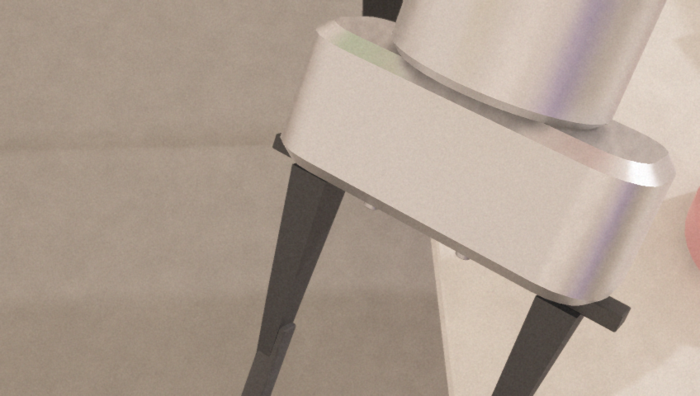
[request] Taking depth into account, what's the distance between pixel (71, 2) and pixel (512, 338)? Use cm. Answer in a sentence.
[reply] Measured in 3D, the distance from pixel (71, 2) to pixel (512, 338) is 158 cm.
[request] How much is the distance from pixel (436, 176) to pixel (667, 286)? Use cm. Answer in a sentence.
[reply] In the real scene, pixel (436, 176) and pixel (667, 286) are separated by 49 cm, point to point.
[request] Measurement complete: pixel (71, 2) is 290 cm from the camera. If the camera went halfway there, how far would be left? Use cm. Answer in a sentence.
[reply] It works out to 145 cm.
